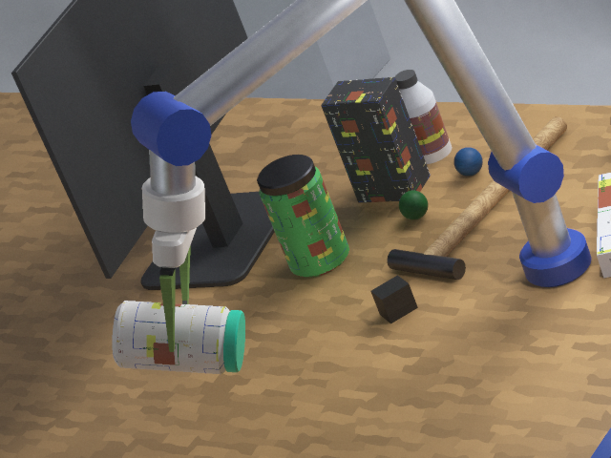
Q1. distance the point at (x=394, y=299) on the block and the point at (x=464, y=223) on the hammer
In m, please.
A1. 0.18

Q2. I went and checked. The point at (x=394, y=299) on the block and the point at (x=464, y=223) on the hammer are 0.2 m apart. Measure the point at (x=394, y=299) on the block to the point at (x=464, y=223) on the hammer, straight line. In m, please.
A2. 0.2

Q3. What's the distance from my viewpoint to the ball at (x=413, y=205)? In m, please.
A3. 3.44

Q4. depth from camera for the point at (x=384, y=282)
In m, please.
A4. 3.26

